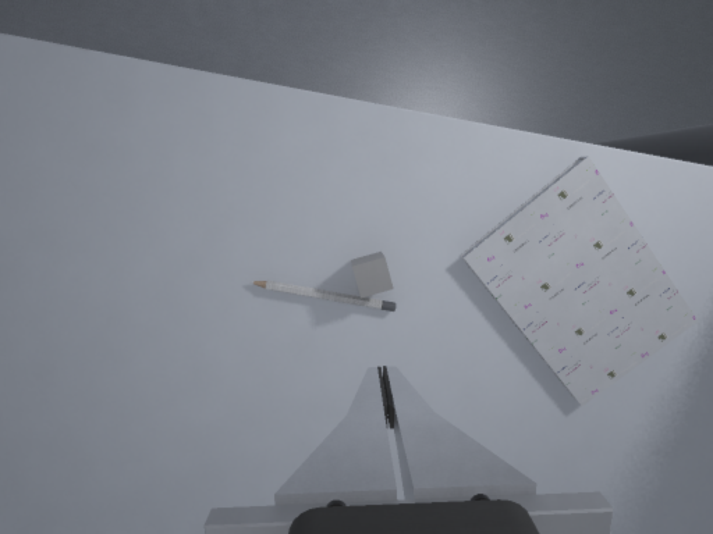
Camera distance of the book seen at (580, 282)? I'd say 37.7 centimetres.
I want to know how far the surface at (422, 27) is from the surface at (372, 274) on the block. About 82.8 centimetres apart.
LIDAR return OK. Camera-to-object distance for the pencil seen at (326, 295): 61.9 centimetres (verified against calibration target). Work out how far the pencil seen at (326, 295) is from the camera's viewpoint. 61.9 centimetres from the camera.
